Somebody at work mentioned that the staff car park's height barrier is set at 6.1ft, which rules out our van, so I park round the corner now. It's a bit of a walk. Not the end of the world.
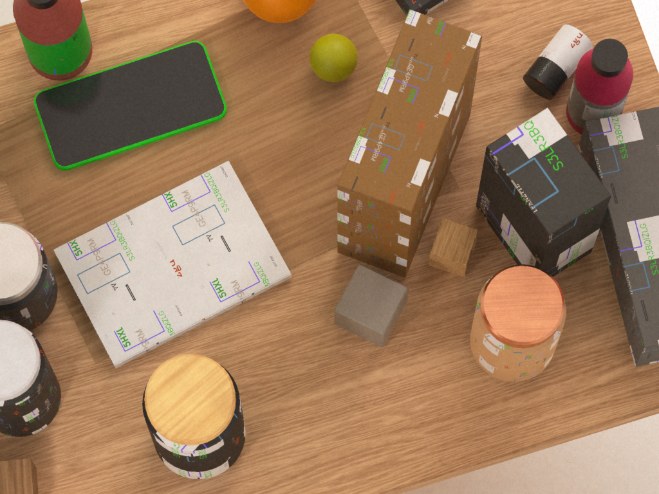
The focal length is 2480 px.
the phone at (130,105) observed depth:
7.2ft
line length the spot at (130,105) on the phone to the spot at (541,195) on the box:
1.3ft
